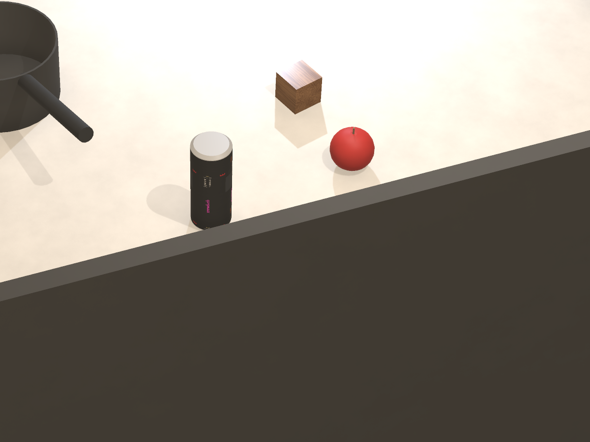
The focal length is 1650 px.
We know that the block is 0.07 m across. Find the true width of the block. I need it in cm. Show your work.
Physical size = 7.0 cm, as given
So the width is 7.0 cm.
